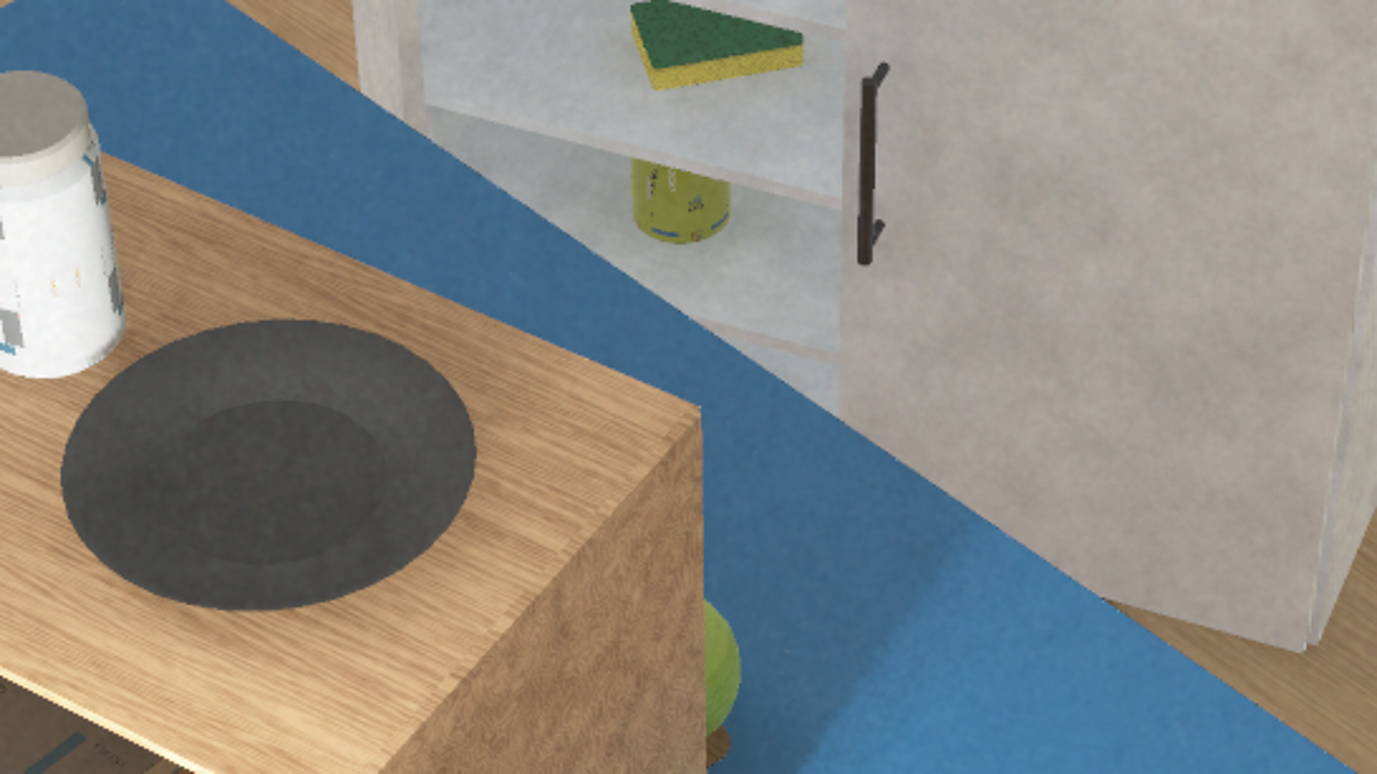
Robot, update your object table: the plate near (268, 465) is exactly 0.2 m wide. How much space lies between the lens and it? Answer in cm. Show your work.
Actual size = 20.0 cm (given)
Endpoints: (61, 466), (472, 466)
Apparent size = 472 - 61 = 411 px
Focal length ≈ 3990 px
Distance = focal length × actual size / apparent size = 3990 × 20.0 / 411 = 194.2 cm
